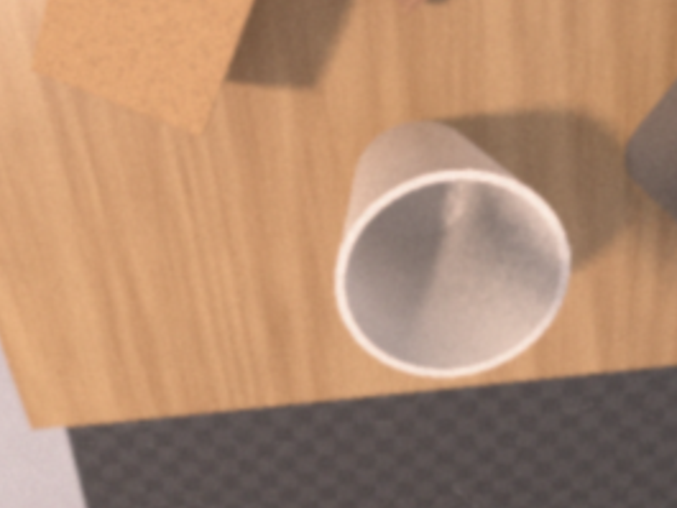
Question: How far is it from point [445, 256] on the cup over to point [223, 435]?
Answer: About 16.1 centimetres

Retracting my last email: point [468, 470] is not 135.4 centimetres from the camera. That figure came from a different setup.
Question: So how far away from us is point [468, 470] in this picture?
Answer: About 44.1 centimetres

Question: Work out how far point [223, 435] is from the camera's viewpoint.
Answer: About 42.4 centimetres

